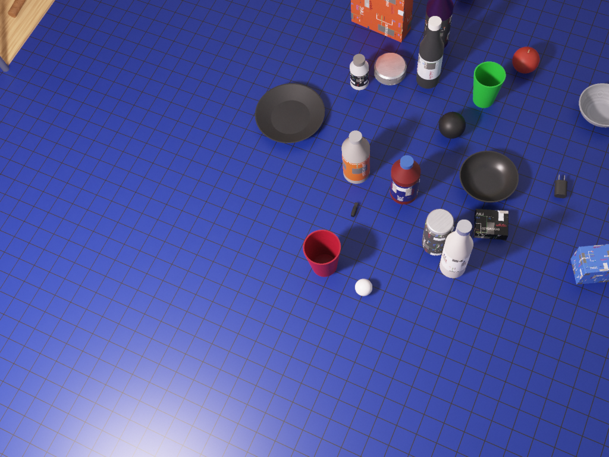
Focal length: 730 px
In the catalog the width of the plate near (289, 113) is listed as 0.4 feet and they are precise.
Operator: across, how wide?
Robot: 0.4 feet
